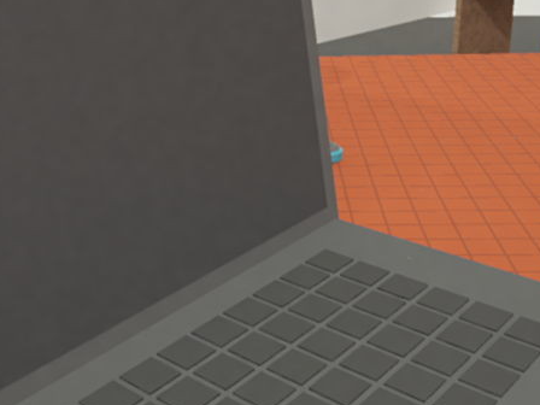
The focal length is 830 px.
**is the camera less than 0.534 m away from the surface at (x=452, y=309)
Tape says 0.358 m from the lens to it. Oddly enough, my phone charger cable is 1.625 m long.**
Yes

